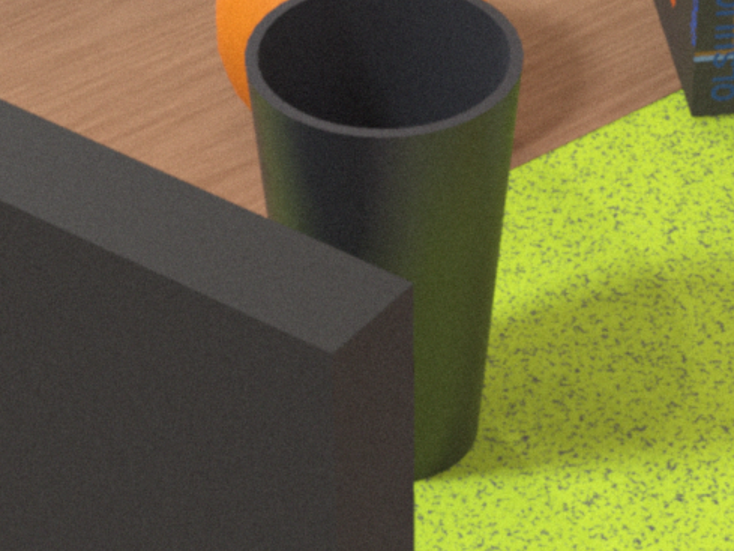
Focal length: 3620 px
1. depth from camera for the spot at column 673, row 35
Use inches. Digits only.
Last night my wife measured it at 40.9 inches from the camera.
40.9
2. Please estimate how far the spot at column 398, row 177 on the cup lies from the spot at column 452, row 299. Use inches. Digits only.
1.8
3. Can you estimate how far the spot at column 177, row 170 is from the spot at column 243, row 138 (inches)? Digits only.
0.9
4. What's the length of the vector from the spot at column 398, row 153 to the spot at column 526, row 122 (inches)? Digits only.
7.8
